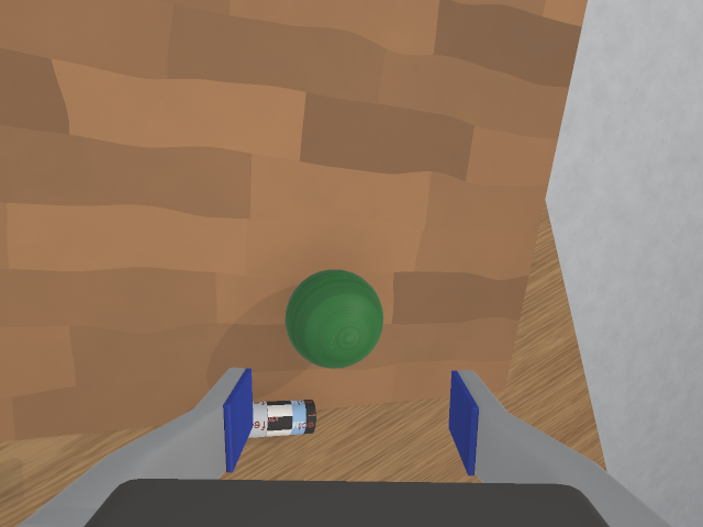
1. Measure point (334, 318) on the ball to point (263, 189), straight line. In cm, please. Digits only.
8.6
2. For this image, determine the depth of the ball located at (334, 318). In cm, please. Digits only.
20.1
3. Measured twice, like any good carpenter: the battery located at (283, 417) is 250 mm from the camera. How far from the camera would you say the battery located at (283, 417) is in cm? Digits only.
25
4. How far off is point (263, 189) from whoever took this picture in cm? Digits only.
23
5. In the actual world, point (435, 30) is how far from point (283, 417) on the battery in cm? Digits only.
25.6
